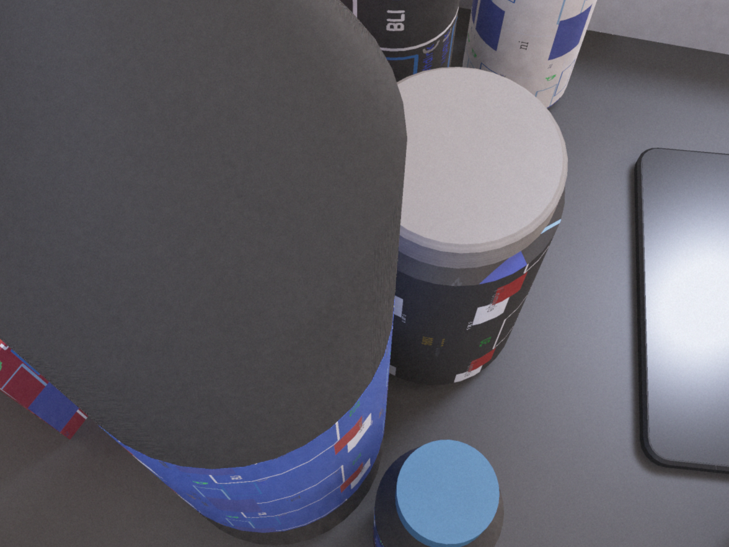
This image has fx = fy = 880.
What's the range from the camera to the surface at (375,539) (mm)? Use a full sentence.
Along the camera's viewing axis, the surface at (375,539) is 313 mm out.
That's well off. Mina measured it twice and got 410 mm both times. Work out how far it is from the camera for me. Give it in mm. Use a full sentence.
Relative to the camera, the surface at (375,539) sits at a depth of 410 mm.
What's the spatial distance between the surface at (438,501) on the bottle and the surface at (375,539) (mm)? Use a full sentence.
Measured in 3D, the distance from the surface at (438,501) on the bottle to the surface at (375,539) is 89 mm.
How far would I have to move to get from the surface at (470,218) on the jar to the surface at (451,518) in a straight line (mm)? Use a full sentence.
Going straight from the surface at (470,218) on the jar to the surface at (451,518) covers 114 mm.
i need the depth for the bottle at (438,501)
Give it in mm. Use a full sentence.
Relative to the camera, the bottle at (438,501) sits at a depth of 333 mm.
